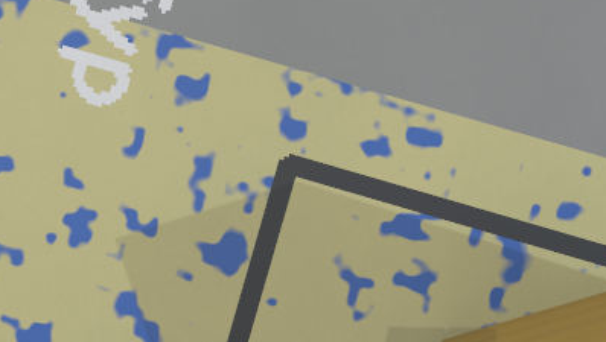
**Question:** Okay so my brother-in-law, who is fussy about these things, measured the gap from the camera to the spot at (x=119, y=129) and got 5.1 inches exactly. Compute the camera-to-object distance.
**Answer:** 5.1 inches

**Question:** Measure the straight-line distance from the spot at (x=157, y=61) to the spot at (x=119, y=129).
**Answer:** 0.5 inches

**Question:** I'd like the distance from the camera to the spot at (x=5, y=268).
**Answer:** 5.2 inches

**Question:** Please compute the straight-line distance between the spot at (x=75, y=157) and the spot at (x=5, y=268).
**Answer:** 0.8 inches

